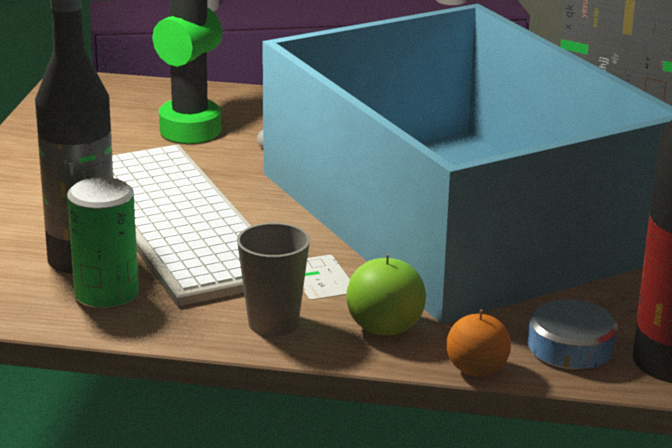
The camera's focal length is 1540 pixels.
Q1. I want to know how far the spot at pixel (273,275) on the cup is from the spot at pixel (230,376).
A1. Straight line: 0.11 m.

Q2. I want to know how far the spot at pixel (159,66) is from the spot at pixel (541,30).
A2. Roughly 1.78 m in a straight line.

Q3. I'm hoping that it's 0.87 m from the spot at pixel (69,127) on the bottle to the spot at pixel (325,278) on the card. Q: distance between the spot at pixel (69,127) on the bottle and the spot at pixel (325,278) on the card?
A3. My estimate is 0.31 m.

